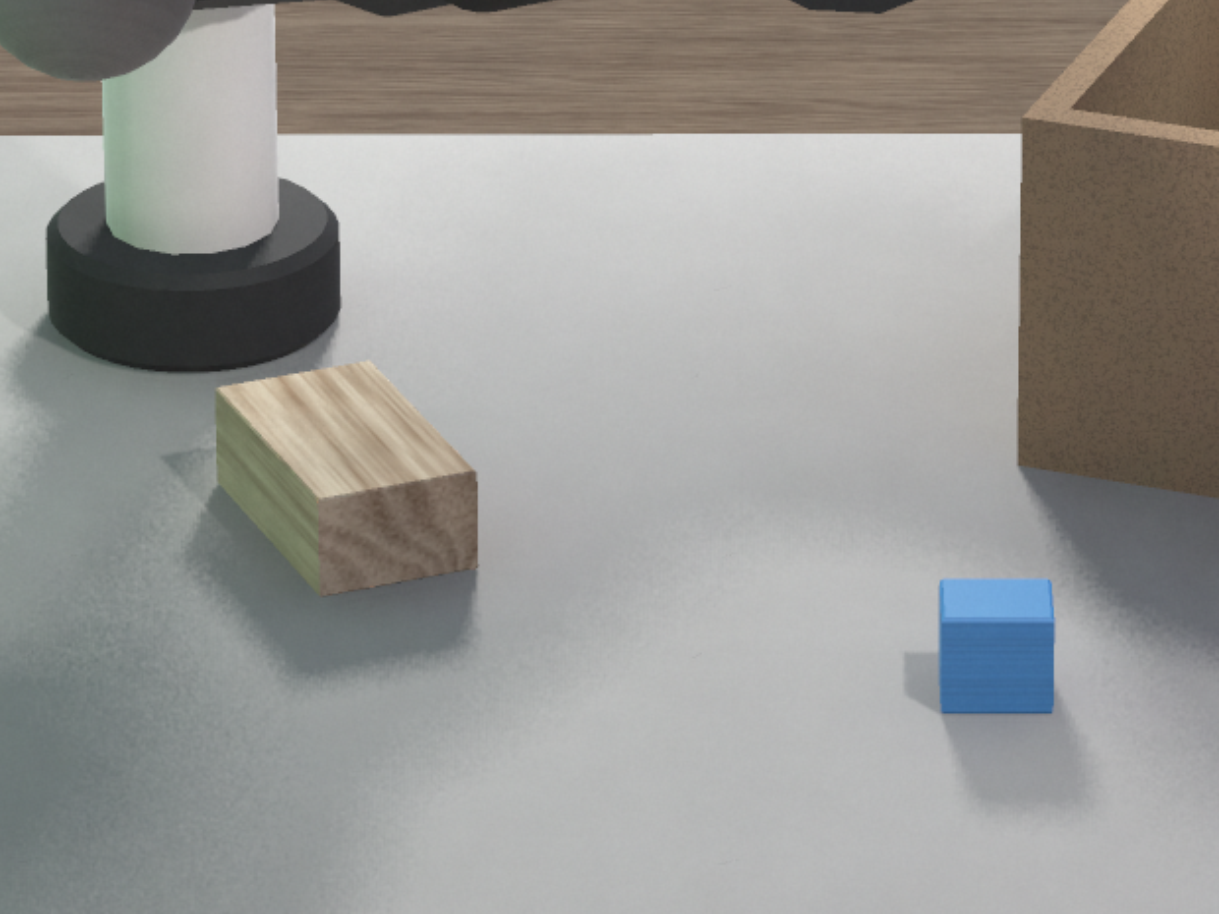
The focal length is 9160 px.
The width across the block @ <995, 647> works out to 0.03 meters.
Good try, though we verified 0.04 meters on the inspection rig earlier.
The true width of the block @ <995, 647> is 0.04 meters.
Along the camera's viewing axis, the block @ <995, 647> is 3.22 meters out.
